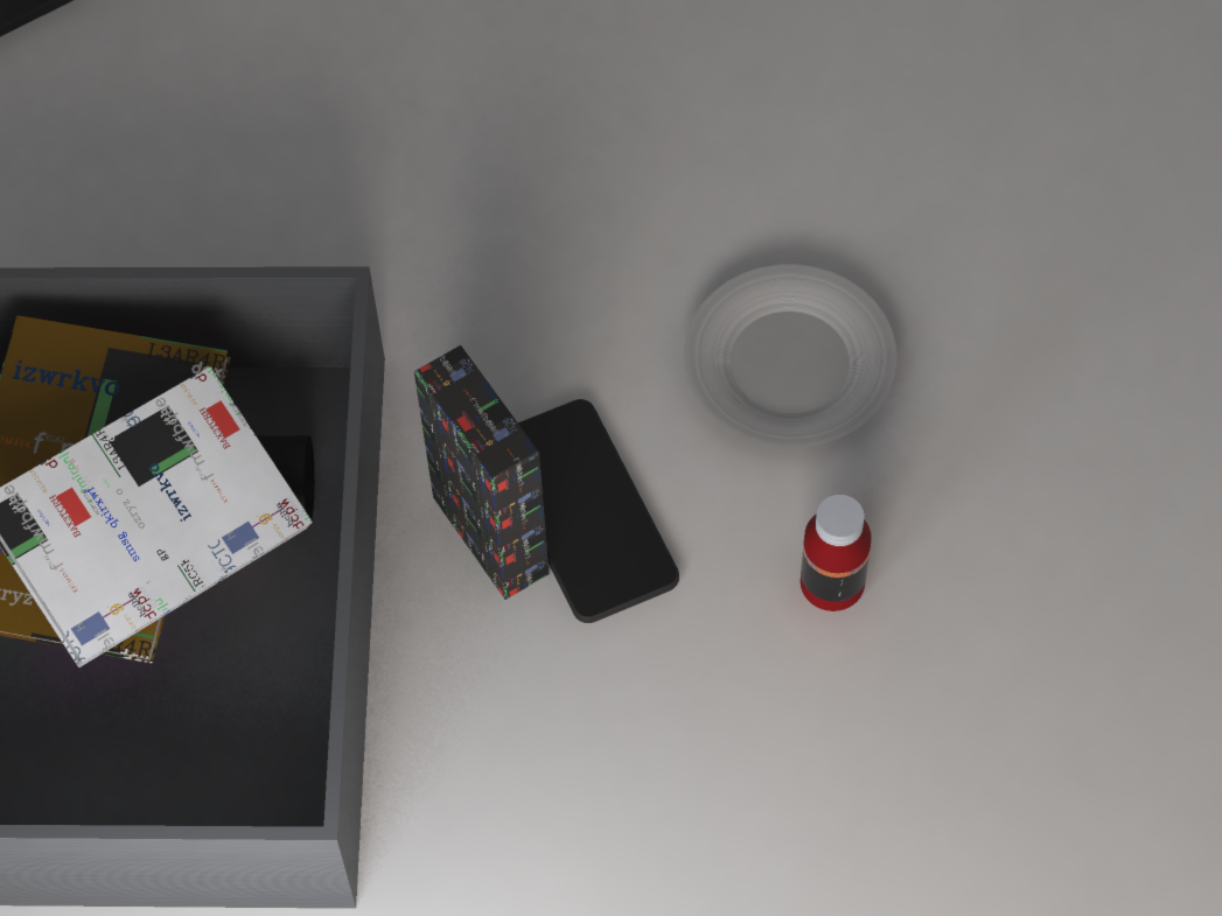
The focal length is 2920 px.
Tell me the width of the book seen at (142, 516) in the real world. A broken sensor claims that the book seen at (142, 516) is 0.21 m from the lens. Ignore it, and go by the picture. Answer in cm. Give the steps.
Distance ≈ 184.0 cm
Edges: (93, 433), (193, 597)
Apparent size = √((193 - 93)² + (597 - 433)²) = 192 px
Physical size = distance · apparent size / focal length = 184.0 · 192 / 2920 = 12.1 cm
